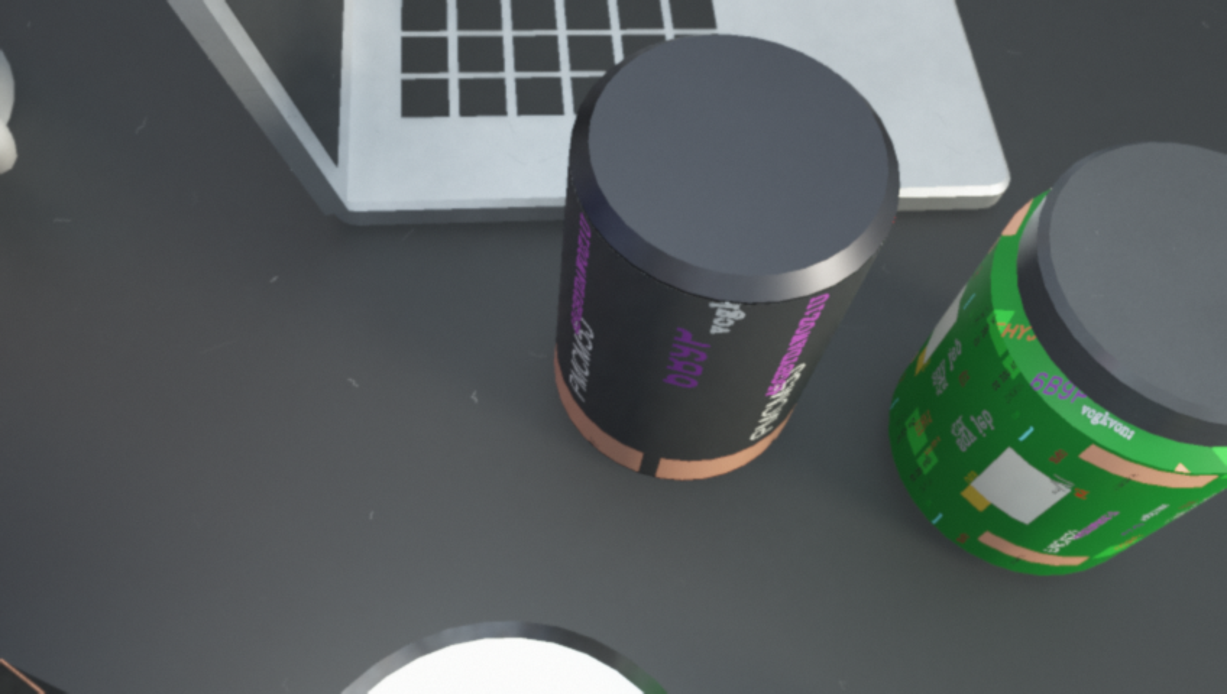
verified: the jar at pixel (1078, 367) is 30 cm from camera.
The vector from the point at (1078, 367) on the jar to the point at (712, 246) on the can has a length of 10.9 cm.
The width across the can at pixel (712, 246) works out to 9.3 cm.
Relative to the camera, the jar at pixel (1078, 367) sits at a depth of 30 cm.
